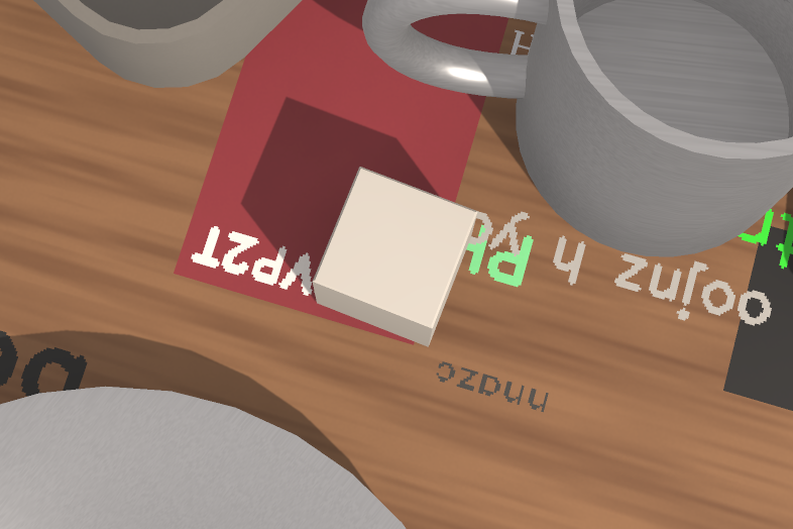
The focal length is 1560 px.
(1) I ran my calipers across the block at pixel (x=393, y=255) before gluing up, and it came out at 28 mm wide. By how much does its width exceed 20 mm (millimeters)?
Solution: 8 mm
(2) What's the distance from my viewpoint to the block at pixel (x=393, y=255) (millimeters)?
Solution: 337 mm
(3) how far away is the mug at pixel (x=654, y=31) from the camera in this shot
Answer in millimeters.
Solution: 373 mm
